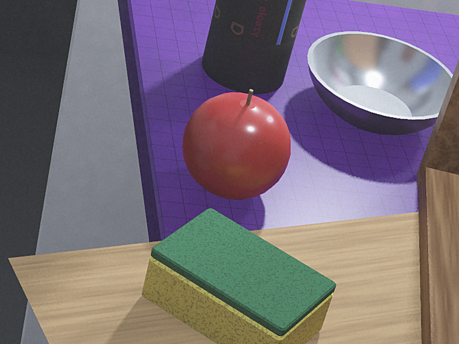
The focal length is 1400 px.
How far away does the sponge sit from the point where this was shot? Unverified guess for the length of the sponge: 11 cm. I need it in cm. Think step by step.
Actual size ≈ 9.9 cm
Edge pixels: (162, 240), (312, 336)
Size in the image = sqrt((312 - 162)^2 + (336 - 240)^2) = 178 px
Distance = focal length * actual size / size in the image = 1400 * 9.9 / 178 = 77.9 cm
